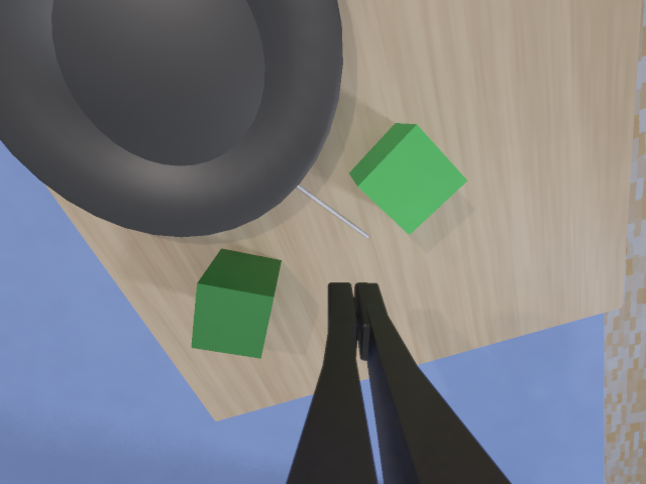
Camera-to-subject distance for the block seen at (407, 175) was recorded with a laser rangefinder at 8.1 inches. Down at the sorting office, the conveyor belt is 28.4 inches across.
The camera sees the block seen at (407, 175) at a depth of 8.1 inches.
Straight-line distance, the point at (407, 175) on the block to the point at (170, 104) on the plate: 7.4 inches.
